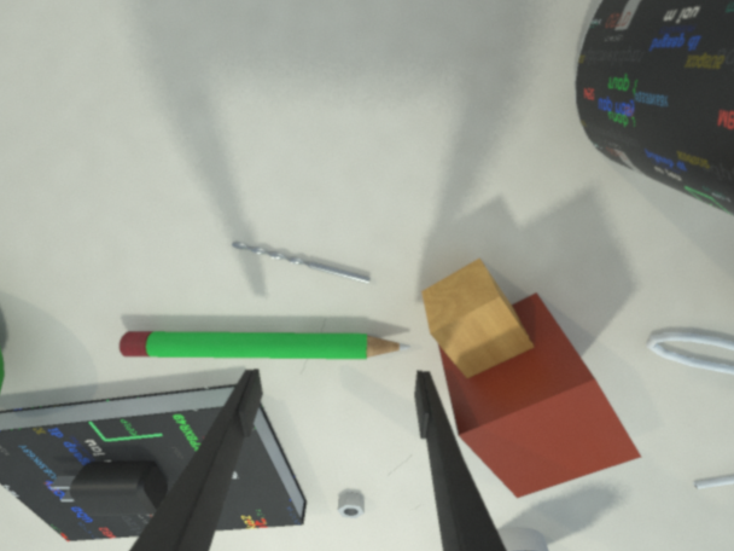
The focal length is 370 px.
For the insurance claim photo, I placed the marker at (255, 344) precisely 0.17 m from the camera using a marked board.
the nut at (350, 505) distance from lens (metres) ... 0.24
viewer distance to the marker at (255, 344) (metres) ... 0.17
